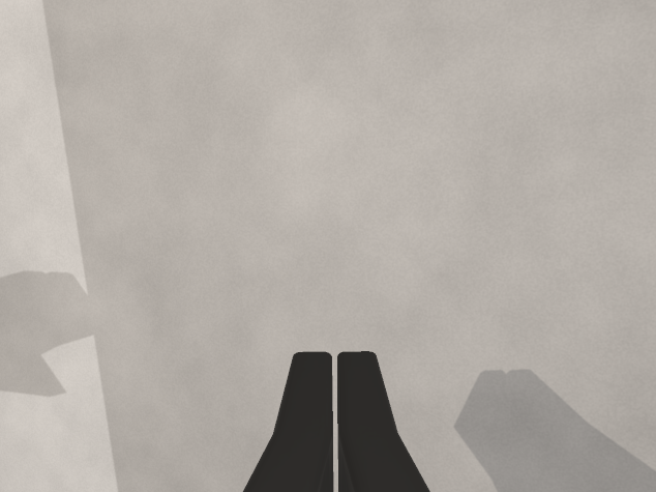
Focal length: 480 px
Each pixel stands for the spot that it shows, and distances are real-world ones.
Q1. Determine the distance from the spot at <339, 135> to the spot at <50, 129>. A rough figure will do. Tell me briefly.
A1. Roughly 5 inches.

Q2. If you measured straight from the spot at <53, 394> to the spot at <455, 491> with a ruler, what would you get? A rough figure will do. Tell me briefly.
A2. Approximately 6 inches.

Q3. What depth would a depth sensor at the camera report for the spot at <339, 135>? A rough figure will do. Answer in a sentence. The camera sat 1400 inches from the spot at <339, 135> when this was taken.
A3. It looks closer to 6 inches, so I'd double-check that 1400 inches.

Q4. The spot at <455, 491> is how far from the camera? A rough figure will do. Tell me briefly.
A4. It's about 6 inches away.

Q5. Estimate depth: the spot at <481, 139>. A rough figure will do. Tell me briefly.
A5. Estimated at 5 inches.

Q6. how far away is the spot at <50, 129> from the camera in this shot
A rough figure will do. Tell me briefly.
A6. Roughly 7 inches from the viewpoint.

